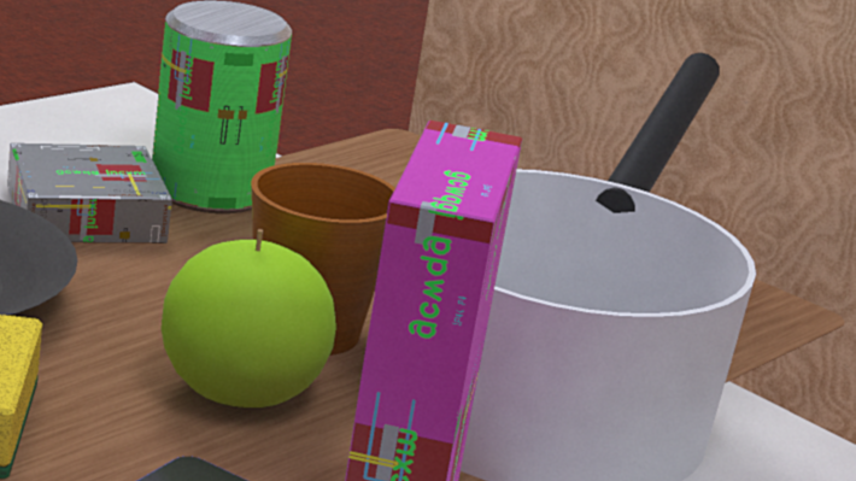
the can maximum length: 0.125 metres
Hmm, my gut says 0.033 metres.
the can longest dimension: 0.125 metres
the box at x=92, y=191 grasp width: 0.093 metres
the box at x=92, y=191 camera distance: 1.075 metres
